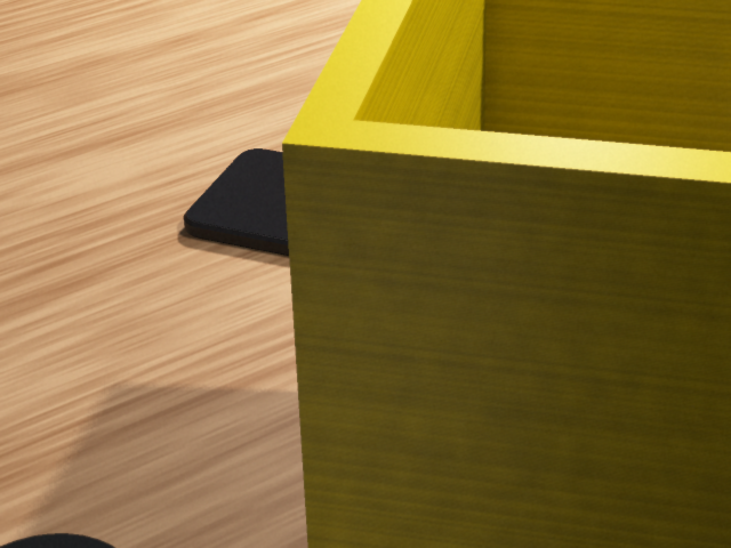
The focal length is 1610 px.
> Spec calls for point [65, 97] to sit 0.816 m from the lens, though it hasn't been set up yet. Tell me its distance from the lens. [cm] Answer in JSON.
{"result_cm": 83.3}
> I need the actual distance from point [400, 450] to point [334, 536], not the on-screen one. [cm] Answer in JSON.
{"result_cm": 3.4}
